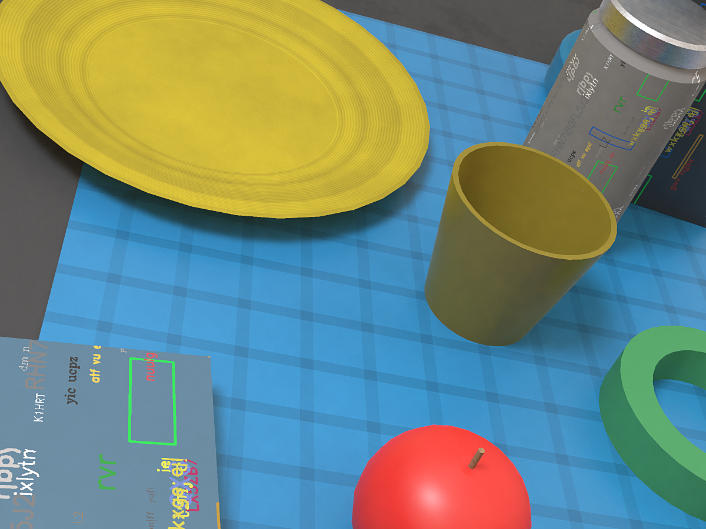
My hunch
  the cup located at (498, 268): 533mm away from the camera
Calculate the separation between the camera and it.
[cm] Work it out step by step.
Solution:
True size ≈ 10.4 cm
Endpoints: (430, 308), (568, 165)
Size in the image = sqrt((568 - 430)^2 + (308 - 165)^2) = 199 px
Focal length ≈ 1050 px
Depth = focal length * true size / size in the image = 1050 * 10.4 / 199 = 54.9 cm
